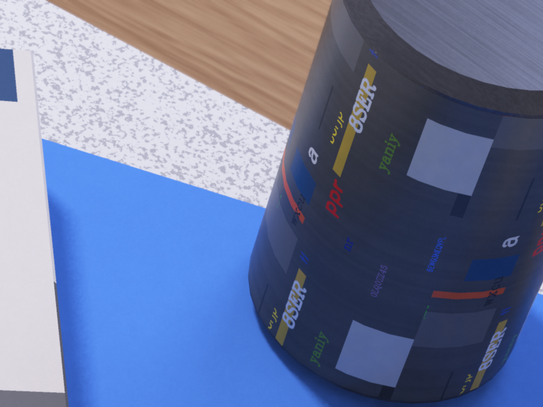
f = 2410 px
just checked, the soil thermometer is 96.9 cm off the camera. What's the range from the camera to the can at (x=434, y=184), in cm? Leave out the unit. 56.3
